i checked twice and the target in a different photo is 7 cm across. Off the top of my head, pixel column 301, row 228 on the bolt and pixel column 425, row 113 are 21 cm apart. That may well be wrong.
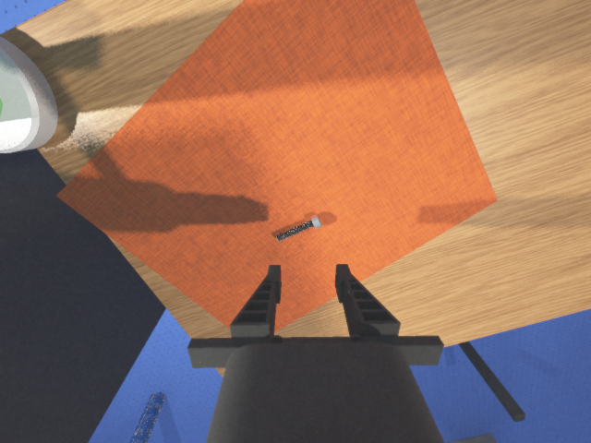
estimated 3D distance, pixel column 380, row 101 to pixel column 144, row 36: 20 cm.
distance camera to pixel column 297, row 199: 25 cm.
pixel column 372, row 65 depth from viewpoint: 20 cm.
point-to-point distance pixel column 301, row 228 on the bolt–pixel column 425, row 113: 16 cm.
